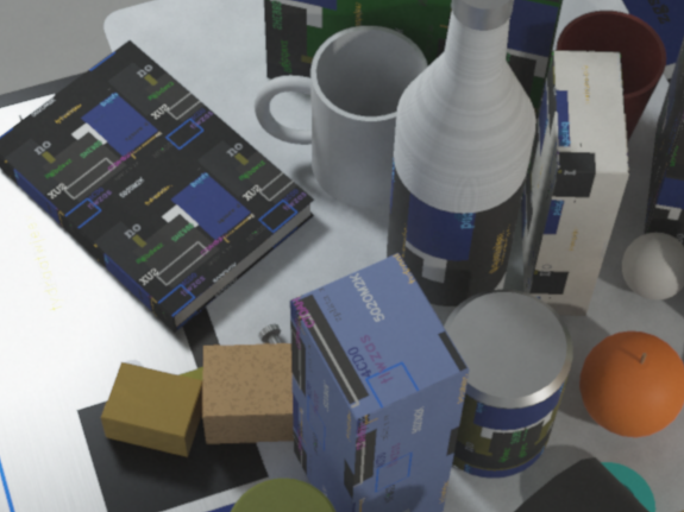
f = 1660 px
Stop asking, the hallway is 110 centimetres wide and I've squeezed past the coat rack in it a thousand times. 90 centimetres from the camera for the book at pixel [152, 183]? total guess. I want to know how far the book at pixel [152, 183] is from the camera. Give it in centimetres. 107 centimetres
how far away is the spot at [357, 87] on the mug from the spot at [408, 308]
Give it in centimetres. 29 centimetres
